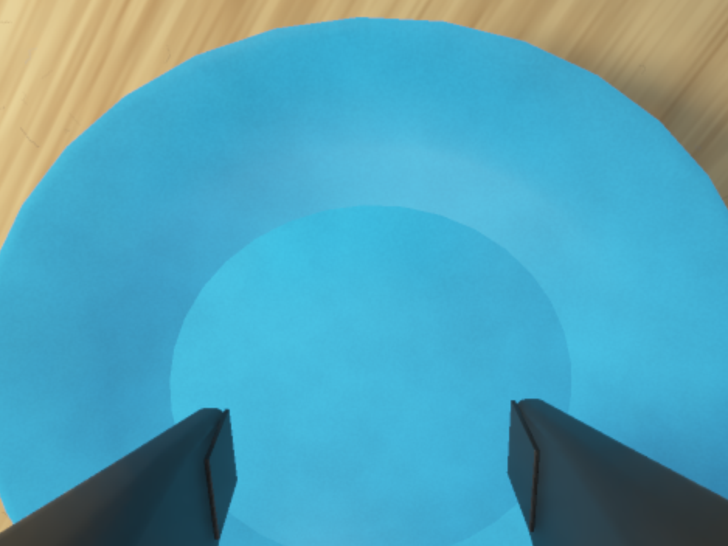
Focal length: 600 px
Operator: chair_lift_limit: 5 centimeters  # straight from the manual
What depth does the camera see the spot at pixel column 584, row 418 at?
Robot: About 19 centimeters
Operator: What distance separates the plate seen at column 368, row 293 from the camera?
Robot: About 17 centimeters
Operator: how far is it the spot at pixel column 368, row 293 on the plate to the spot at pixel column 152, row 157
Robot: About 7 centimeters
